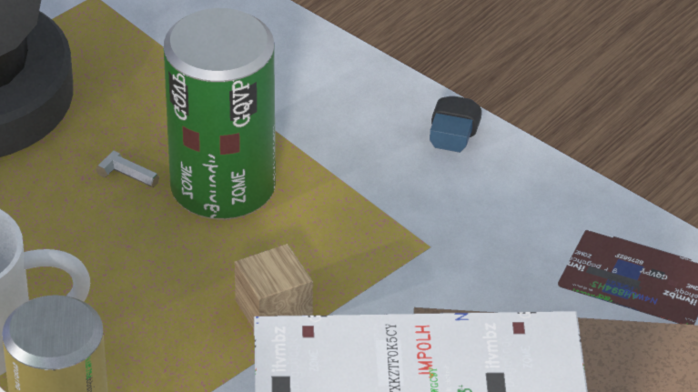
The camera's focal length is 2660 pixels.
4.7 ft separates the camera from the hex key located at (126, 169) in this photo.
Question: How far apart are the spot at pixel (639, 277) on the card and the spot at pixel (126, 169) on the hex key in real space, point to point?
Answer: Around 0.9 ft

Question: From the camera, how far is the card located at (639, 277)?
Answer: Around 4.5 ft

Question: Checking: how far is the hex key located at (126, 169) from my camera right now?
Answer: 4.7 ft

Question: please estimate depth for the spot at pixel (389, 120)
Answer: Around 4.8 ft

